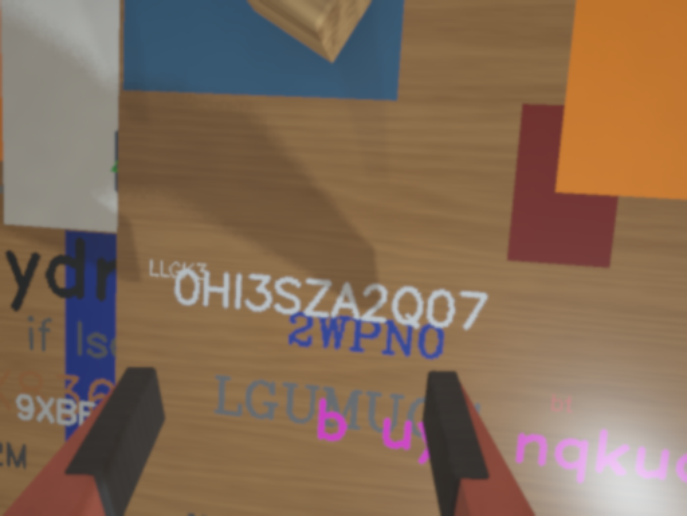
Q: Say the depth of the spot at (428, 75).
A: 0.14 metres
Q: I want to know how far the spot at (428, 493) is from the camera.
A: 0.153 metres
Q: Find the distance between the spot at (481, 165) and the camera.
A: 0.141 metres
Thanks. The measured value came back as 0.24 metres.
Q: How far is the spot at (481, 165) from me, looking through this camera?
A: 0.24 metres
